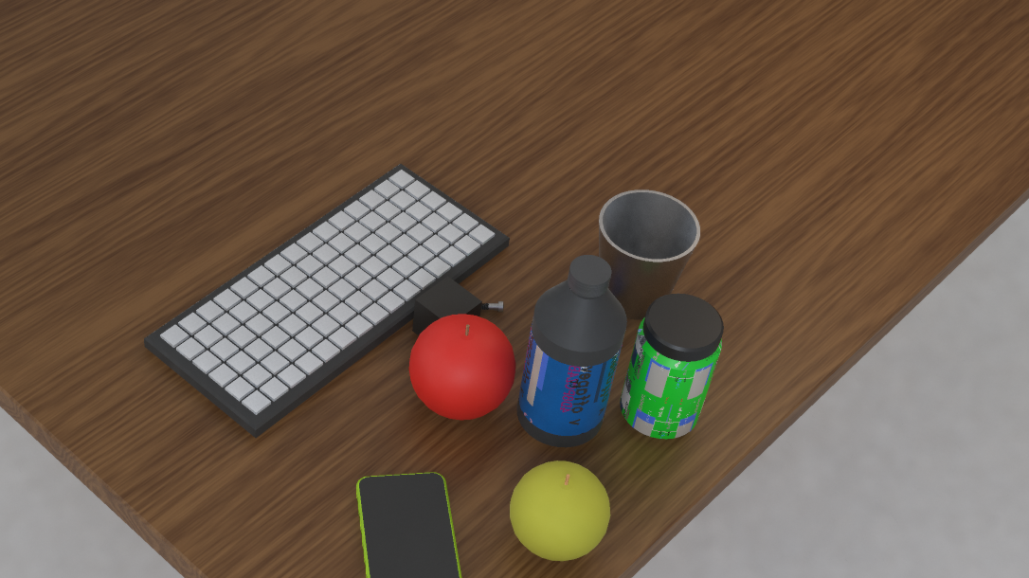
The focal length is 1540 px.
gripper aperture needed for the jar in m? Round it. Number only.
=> 0.06
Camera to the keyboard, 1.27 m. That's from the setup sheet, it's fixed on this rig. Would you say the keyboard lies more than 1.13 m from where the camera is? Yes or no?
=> yes
